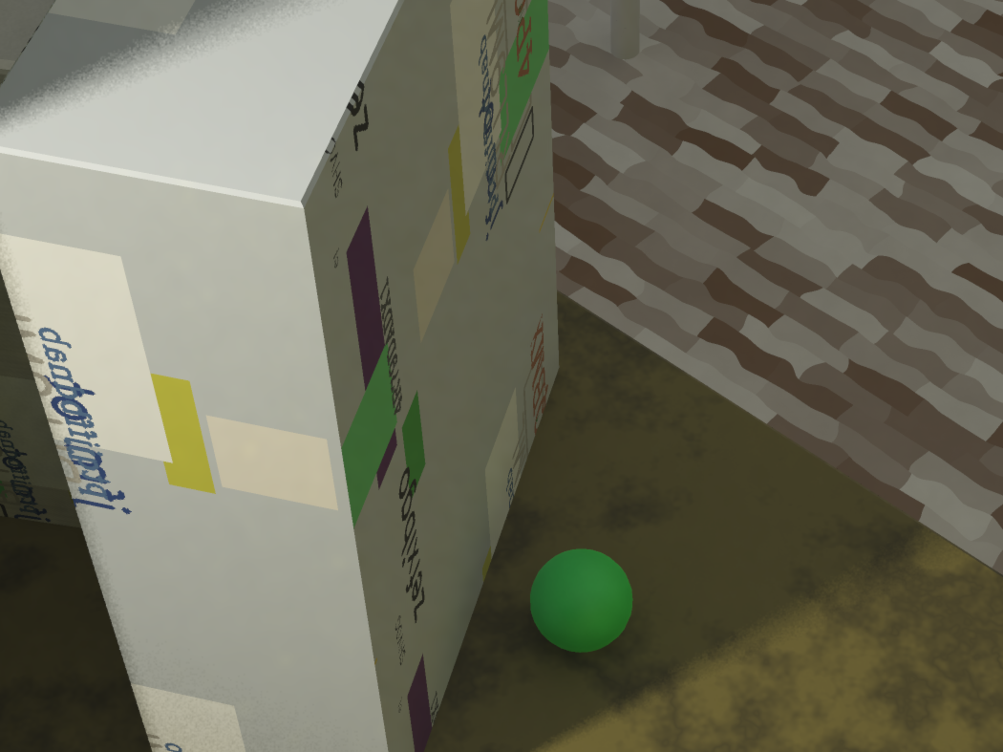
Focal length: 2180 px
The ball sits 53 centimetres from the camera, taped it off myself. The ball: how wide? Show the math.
Depth = 53.0 cm (your figure)
Edge pixels: (530, 600), (631, 600)
Apparent size = 631 − 530 = 101 px
True size = depth × apparent size / focal length = 53.0 × 101 / 2180 = 2.5 cm
